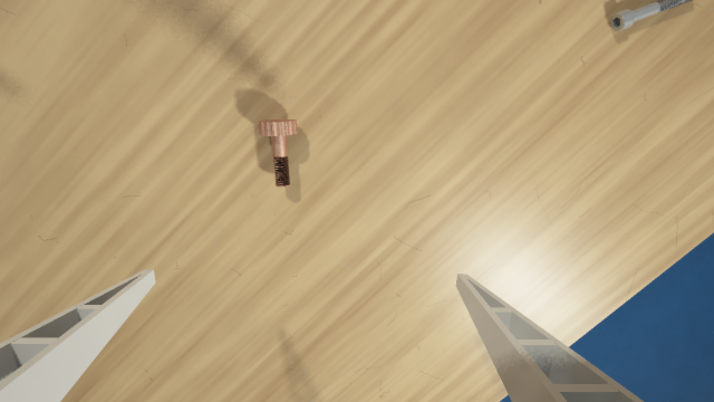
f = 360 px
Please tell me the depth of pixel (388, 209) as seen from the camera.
around 21.2 centimeters
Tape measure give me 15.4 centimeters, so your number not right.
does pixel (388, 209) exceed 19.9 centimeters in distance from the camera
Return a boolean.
false
